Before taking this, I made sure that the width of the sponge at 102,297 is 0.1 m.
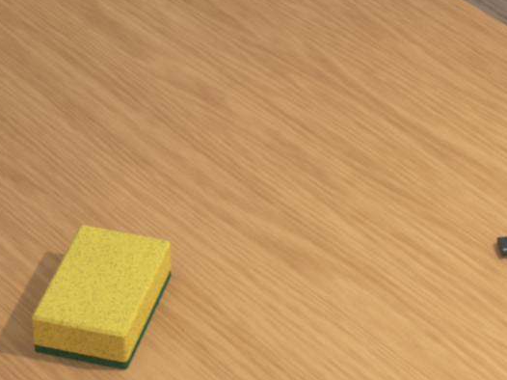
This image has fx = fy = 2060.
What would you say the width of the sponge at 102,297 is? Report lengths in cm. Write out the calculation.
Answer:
Real size ≈ 10.0 cm (your figure)
Answer: 10.0 cm
